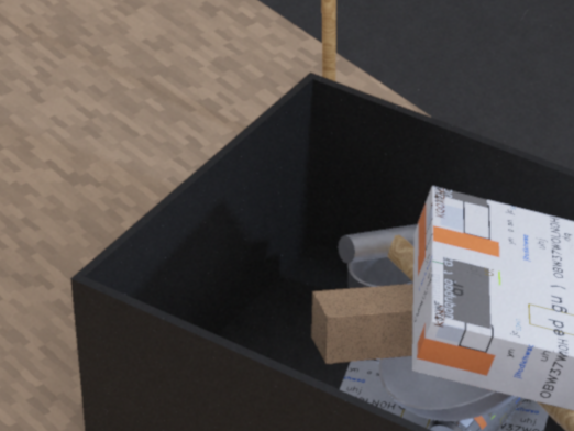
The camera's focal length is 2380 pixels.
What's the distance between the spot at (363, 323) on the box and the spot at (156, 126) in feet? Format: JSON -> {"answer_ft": 2.1}
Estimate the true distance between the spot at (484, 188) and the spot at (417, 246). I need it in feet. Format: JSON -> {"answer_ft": 0.5}
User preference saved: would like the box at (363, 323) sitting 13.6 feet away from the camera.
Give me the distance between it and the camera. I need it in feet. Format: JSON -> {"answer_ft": 7.3}
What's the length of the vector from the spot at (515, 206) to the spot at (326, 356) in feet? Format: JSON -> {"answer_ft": 0.9}
